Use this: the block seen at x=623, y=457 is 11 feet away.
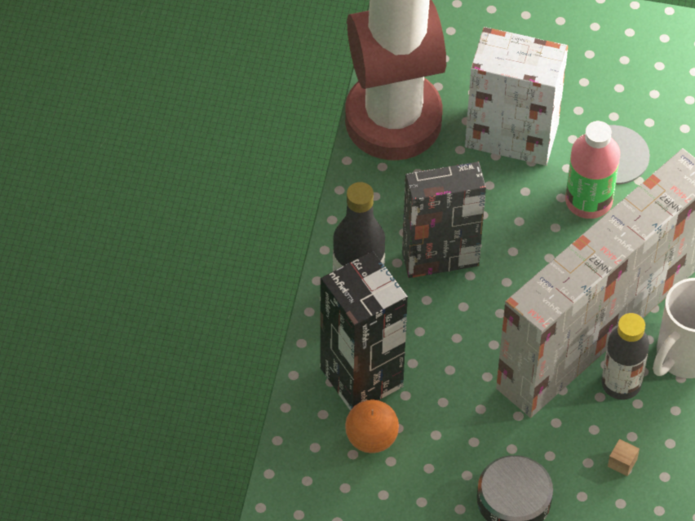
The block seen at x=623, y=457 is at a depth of 11 feet.
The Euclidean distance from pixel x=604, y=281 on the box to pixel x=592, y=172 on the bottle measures 0.7 feet.
